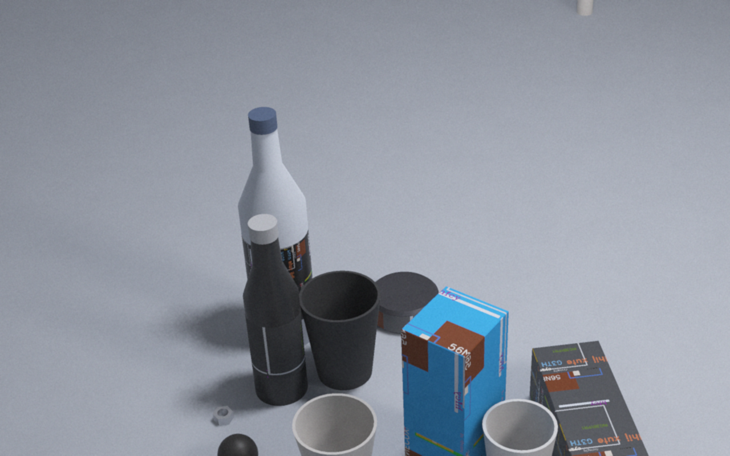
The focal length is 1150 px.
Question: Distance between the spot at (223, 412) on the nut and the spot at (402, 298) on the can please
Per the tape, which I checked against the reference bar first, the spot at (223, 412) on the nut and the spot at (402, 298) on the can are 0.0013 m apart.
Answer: I think there's been a mix-up: it looks like 0.26 m, not 0.0013 m.

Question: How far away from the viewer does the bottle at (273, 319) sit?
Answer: Around 1.21 m.

